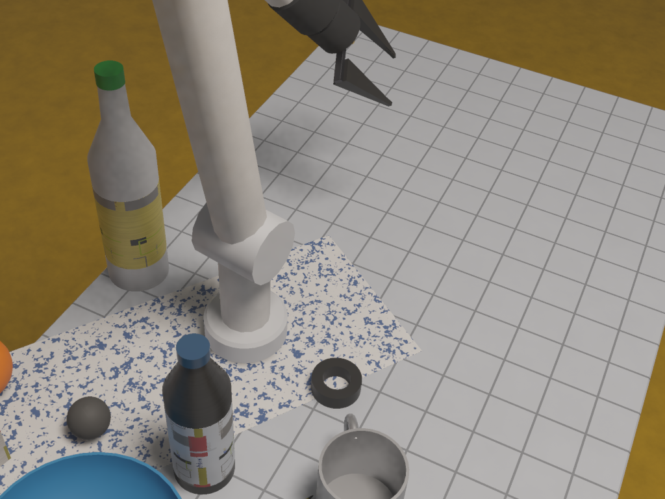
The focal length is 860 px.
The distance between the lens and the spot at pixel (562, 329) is 107 centimetres.
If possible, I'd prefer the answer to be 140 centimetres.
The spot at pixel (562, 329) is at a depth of 107 centimetres.
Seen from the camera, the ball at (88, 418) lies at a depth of 89 centimetres.
